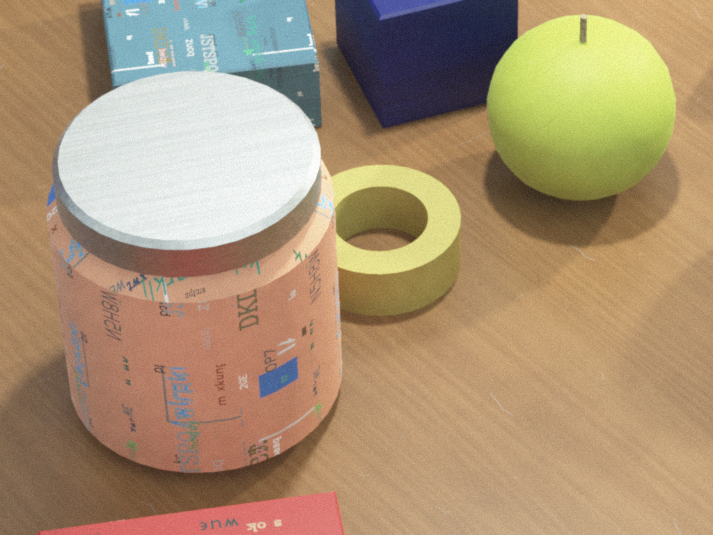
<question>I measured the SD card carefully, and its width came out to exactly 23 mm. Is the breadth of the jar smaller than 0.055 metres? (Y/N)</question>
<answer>N</answer>
